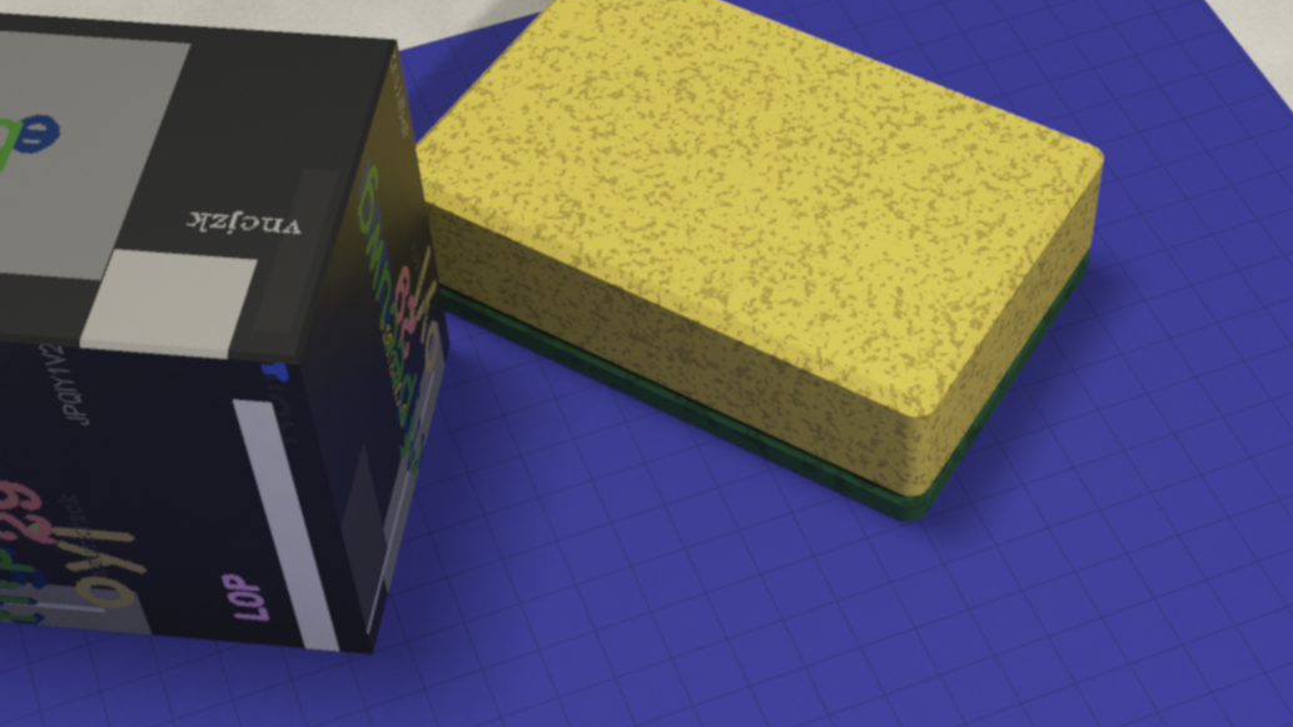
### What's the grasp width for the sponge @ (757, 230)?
0.071 meters

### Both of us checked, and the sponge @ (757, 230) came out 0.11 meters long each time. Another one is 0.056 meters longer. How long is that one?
0.166 meters

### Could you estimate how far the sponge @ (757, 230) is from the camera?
0.394 meters

